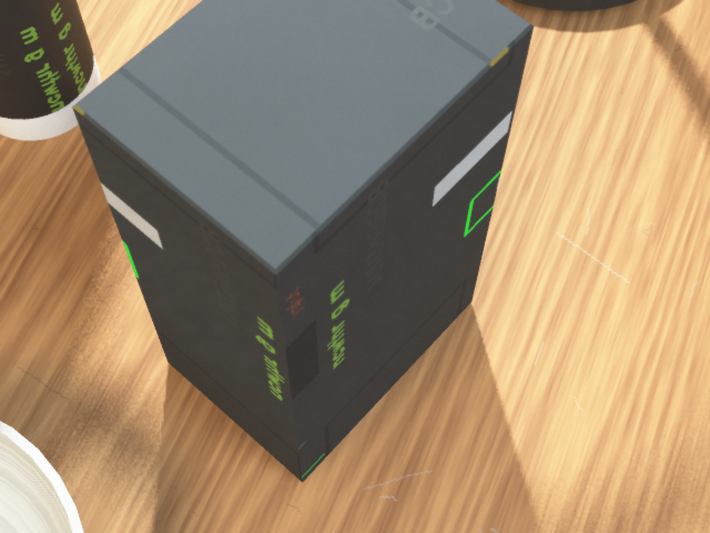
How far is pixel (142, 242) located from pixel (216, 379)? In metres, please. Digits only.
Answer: 0.074
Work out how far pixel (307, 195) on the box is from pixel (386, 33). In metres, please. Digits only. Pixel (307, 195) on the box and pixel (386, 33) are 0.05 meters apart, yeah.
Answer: 0.05
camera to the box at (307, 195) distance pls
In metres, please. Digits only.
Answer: 0.26
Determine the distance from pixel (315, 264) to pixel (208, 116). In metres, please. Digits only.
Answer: 0.044
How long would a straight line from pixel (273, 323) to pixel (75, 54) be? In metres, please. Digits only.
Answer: 0.202
